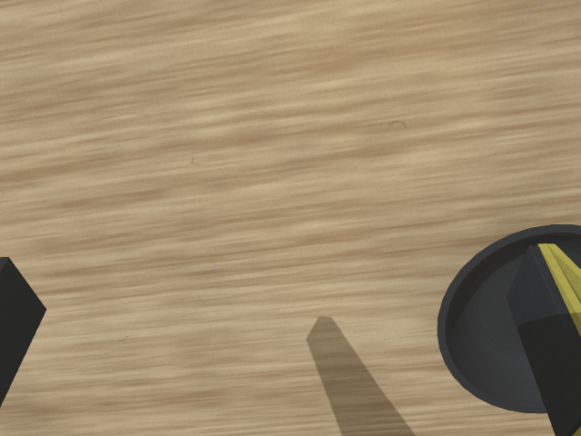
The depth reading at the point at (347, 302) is 19.4 cm.
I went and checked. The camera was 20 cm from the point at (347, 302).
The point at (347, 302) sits 20 cm from the camera.
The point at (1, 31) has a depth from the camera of 18.2 cm.
